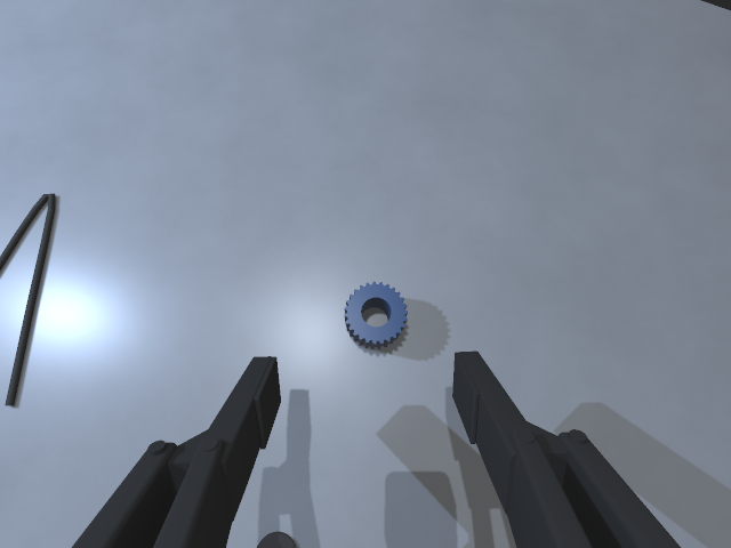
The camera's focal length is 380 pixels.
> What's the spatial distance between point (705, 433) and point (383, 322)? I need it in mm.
roughly 193 mm
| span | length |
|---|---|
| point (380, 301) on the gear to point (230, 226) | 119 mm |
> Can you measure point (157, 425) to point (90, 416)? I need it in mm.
roughly 39 mm
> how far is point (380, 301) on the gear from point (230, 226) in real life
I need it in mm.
119 mm
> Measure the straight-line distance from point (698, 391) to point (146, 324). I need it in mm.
roughly 346 mm
